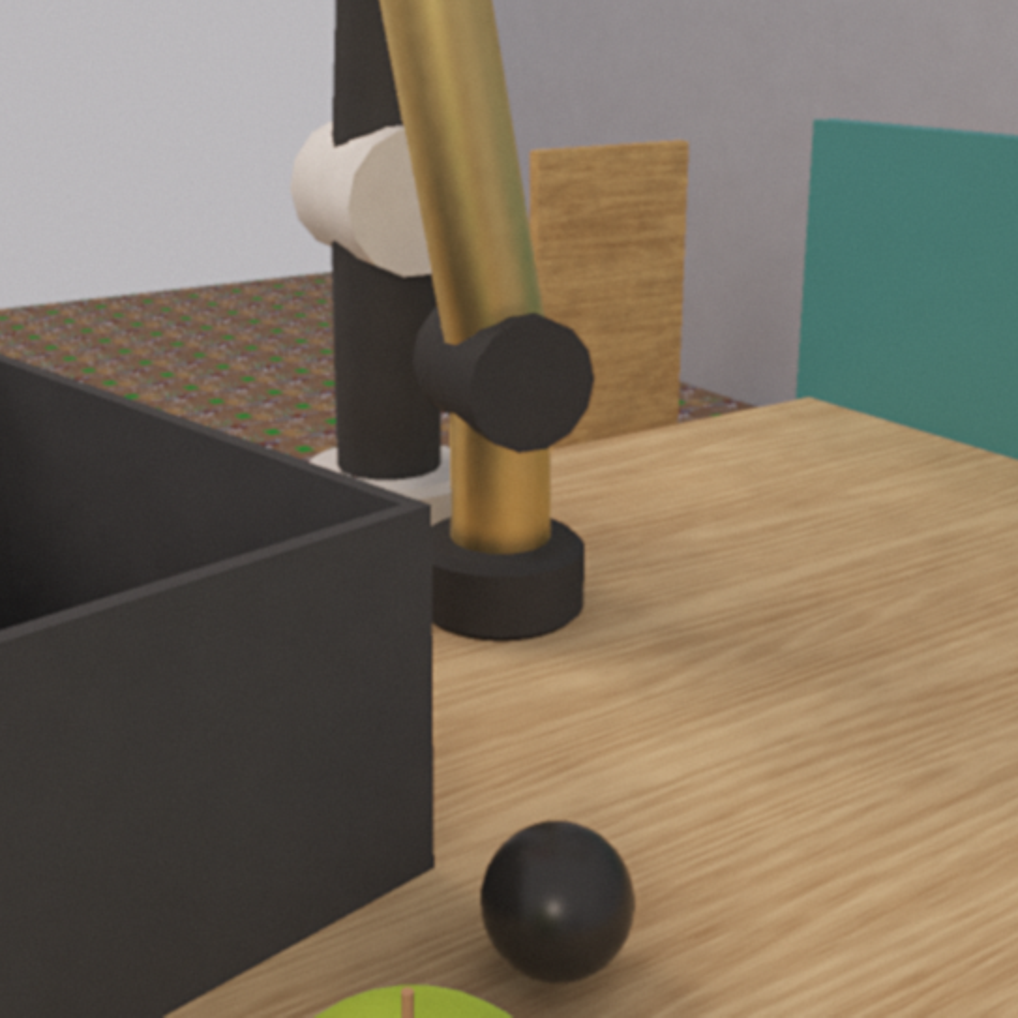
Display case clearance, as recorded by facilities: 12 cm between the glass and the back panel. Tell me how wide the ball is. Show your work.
Distance ≈ 39.2 cm
Endpoints: (480, 901), (634, 901)
Apparent size = 634 - 480 = 154 px
Focal length ≈ 1460 px
Actual size = distance · apparent size / focal length = 39.2 · 154 / 1460 = 4.1 cm
